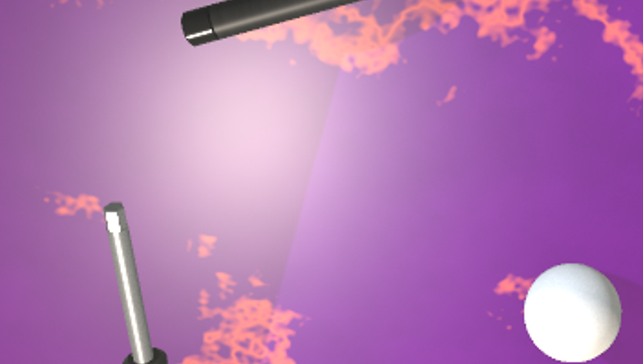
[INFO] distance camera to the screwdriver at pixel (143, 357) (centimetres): 48.9
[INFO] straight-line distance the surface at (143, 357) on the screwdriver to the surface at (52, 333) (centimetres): 4.7
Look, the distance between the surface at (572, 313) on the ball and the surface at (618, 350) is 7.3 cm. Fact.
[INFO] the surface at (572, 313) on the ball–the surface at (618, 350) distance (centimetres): 7.3
